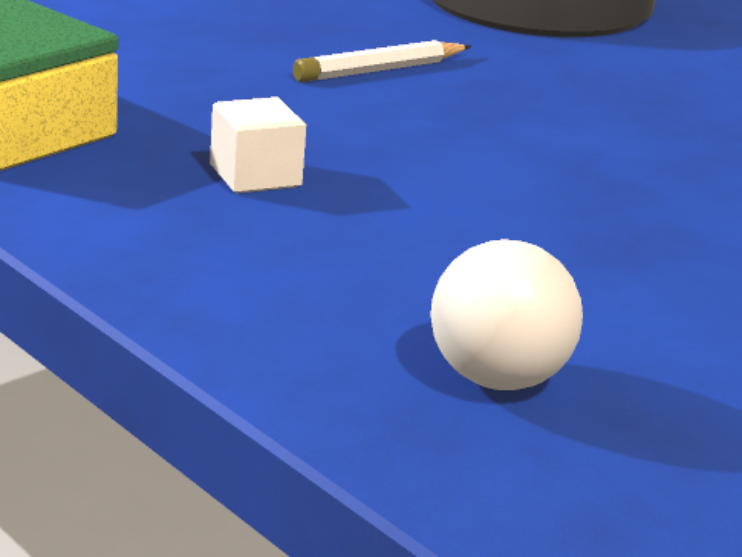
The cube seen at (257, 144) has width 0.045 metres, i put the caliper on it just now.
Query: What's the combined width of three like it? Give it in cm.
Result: It works out to 13.5 cm.
